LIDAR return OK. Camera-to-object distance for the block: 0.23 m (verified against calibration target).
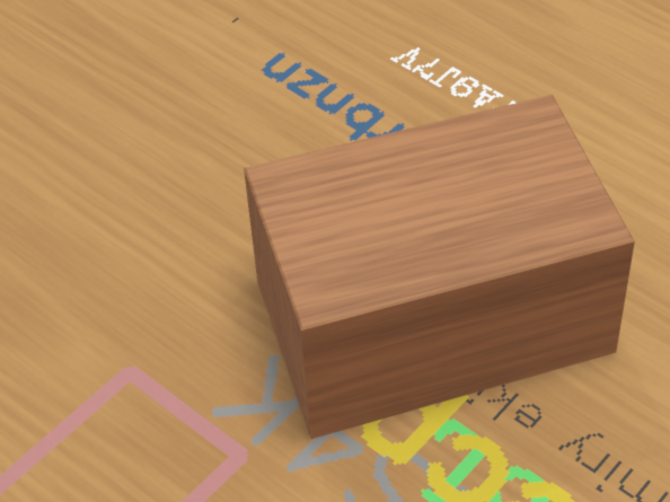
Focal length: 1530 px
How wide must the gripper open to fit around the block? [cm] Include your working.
Depth = 23.0 cm (as stated)
Opposite edges: (267, 306), (615, 207)
Apparent span = sqrt((615 - 267)^2 + (306 - 207)^2) = 362 px
Real span = depth * apparent span / focal length = 23.0 * 362 / 1530 = 5.4 cm
